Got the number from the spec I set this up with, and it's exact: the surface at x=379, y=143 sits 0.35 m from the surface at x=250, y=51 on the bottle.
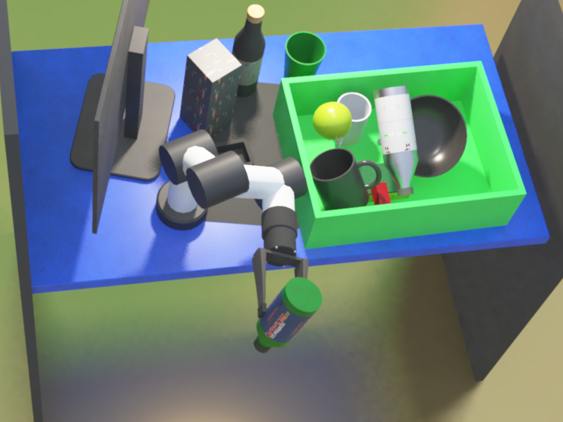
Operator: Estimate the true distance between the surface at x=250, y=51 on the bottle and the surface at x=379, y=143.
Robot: 0.35 m
